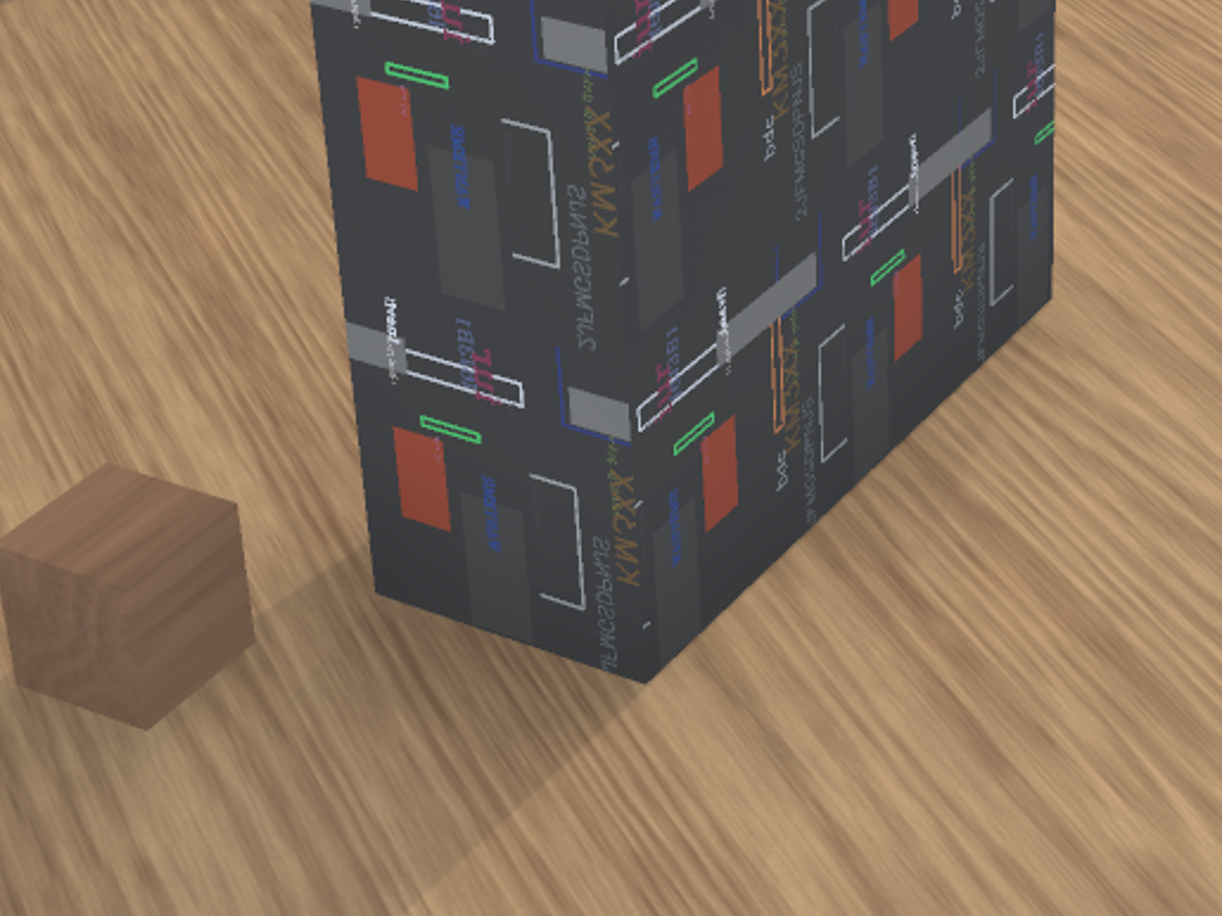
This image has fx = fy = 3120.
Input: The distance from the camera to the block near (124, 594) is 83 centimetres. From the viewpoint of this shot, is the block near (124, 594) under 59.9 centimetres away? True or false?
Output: False.
